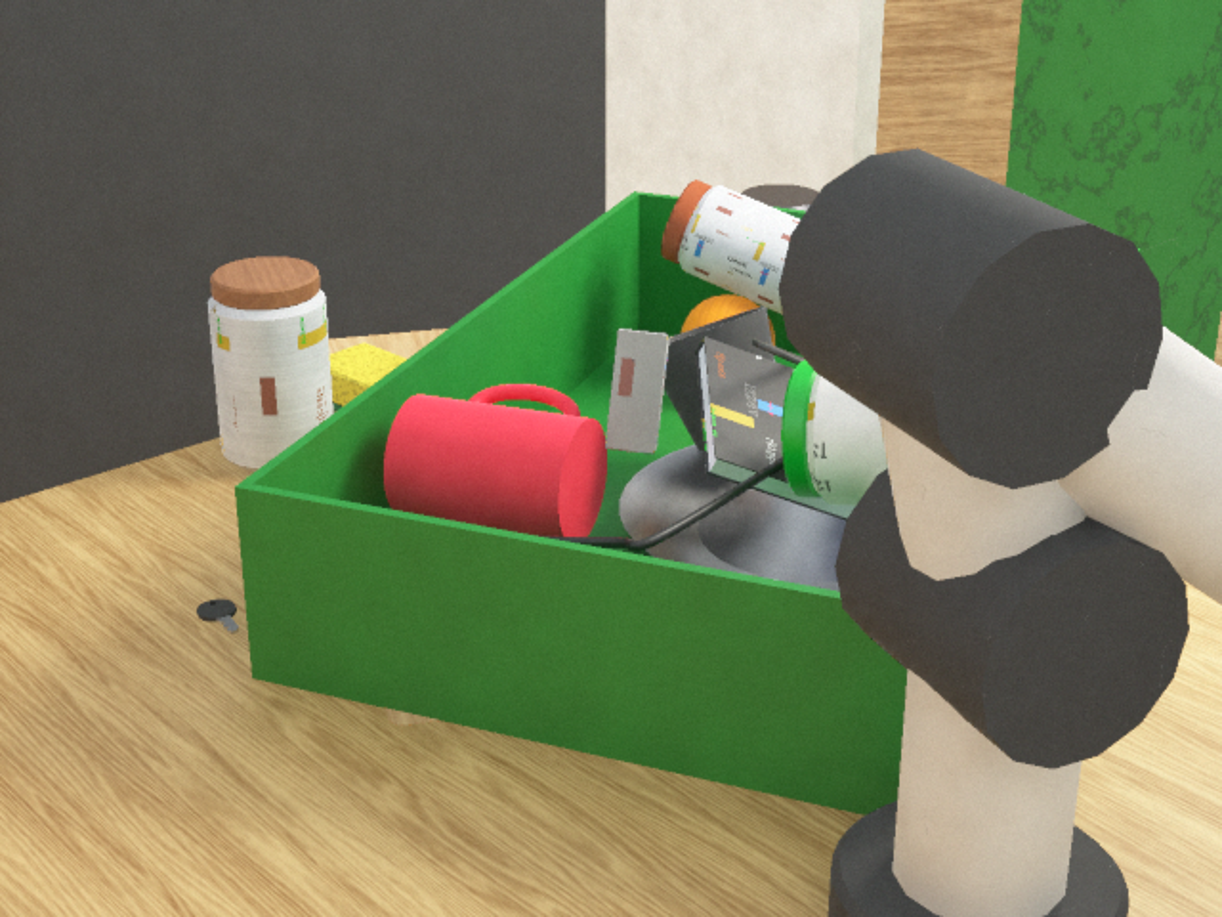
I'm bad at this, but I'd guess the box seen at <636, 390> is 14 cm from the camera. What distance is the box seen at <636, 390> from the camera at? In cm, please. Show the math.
True size ≈ 3.0 cm
Edge pixels: (611, 388), (660, 394)
Apparent size = √((660 - 611)² + (394 - 388)²) = 49 px
Focal length ≈ 1880 px
Depth = focal length · true size / apparent size = 1880 · 3.0 / 49 = 115.1 cm
